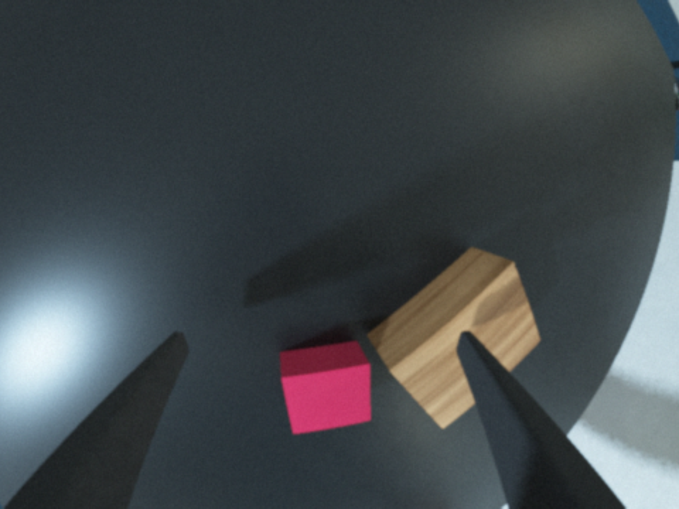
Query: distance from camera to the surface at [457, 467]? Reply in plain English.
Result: Around 6.9 inches.
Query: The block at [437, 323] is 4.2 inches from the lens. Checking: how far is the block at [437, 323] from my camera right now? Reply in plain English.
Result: Depth: 4.2 inches.
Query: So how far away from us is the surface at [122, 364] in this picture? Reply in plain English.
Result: It's 4.3 inches away.
